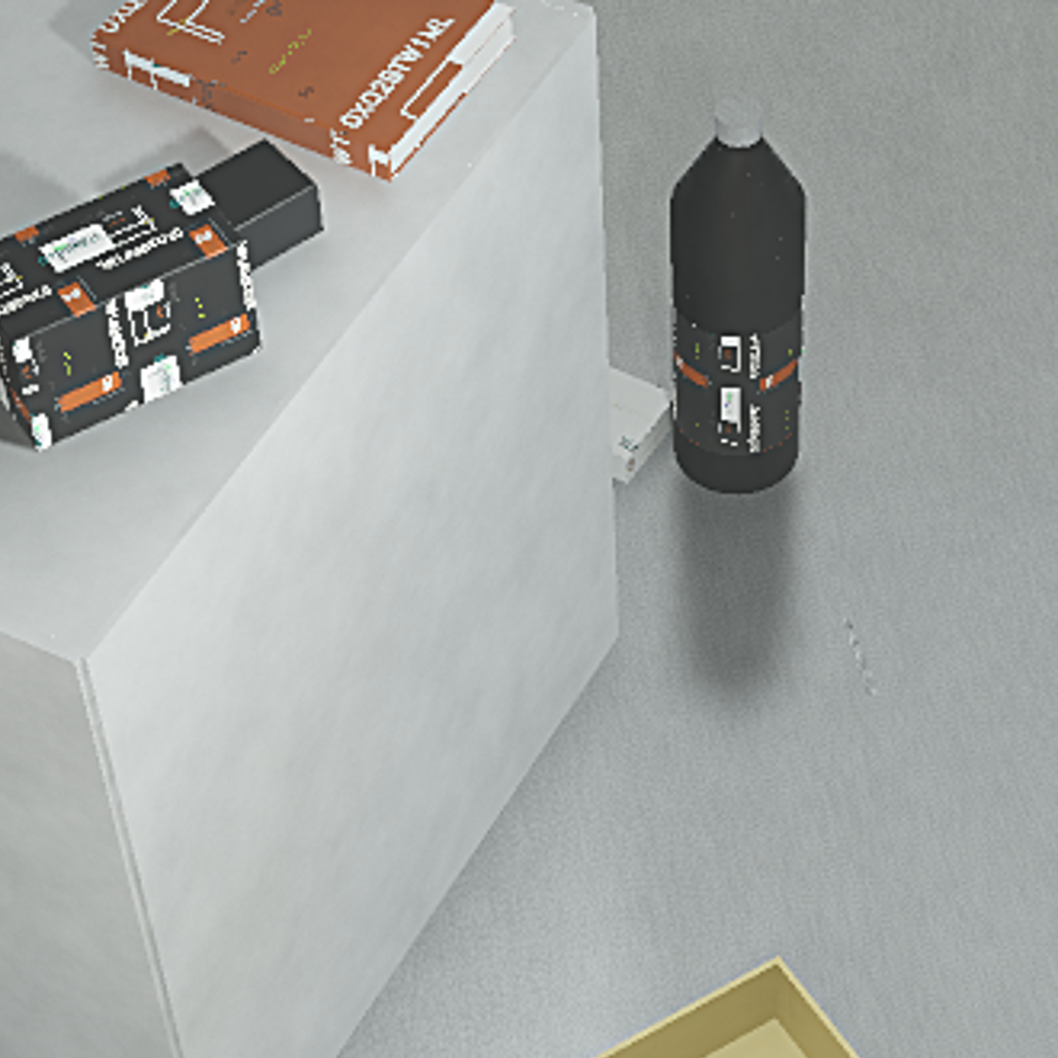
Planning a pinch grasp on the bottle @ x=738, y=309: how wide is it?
roughly 0.09 m
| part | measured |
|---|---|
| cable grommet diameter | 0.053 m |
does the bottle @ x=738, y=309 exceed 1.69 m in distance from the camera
yes
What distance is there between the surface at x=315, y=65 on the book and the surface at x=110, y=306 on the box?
roughly 0.24 m
